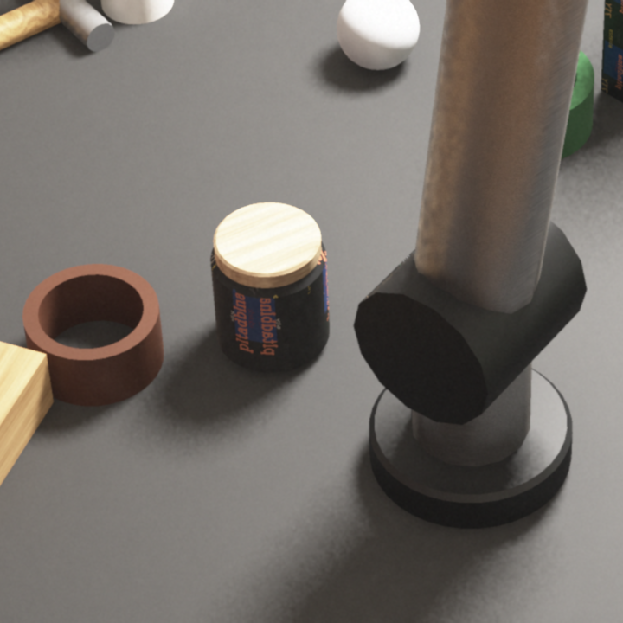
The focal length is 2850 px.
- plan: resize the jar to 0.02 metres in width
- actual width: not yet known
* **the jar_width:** 0.08 metres
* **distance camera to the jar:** 2.02 metres
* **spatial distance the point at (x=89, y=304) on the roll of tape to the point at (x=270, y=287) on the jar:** 0.17 metres
